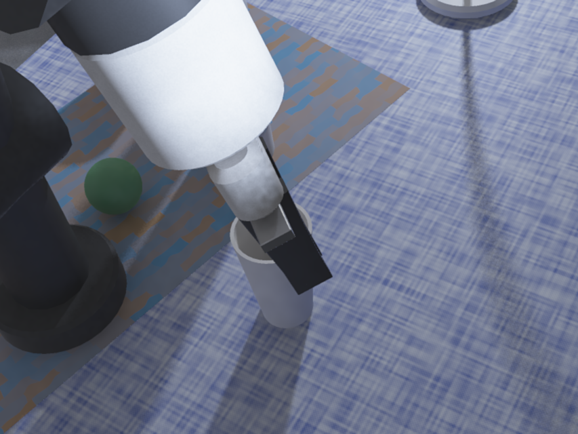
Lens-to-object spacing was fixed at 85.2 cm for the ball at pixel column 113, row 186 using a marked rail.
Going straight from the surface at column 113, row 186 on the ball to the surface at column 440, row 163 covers 34.2 cm.
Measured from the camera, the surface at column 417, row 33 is 102.6 cm away.
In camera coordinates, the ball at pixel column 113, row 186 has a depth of 85.2 cm.
